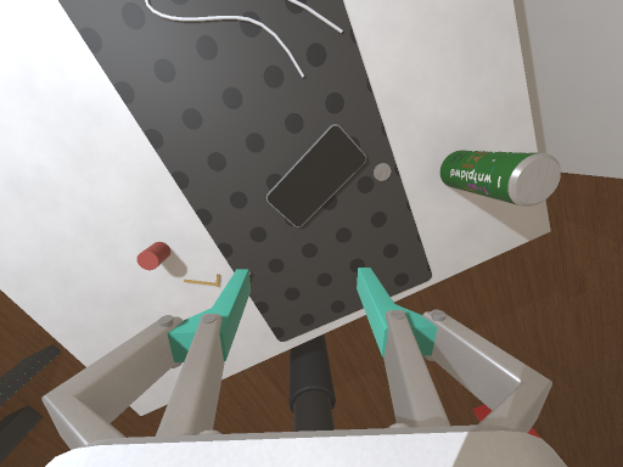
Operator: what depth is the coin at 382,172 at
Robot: 366 millimetres
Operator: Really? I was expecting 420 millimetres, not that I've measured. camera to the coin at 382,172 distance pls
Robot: 366 millimetres
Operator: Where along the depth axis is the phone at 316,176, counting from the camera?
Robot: 356 millimetres
